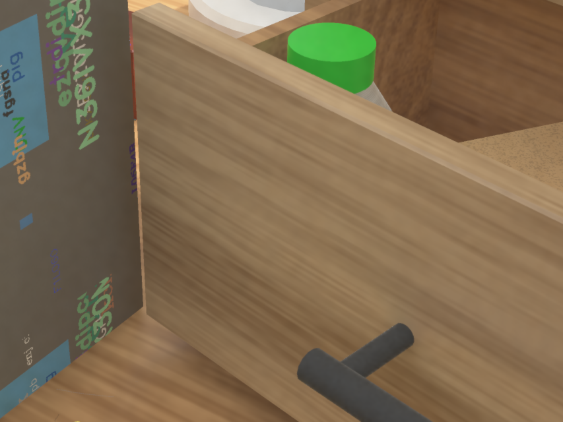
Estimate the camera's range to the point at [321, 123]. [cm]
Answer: About 35.2 centimetres
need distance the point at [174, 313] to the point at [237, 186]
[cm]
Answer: About 8 centimetres
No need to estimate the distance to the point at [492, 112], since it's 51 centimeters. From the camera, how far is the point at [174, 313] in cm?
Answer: About 45.3 centimetres
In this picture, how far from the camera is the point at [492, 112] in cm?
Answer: 51 centimetres
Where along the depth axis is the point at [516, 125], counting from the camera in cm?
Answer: About 50.3 centimetres
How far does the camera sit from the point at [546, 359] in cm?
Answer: About 32.4 centimetres
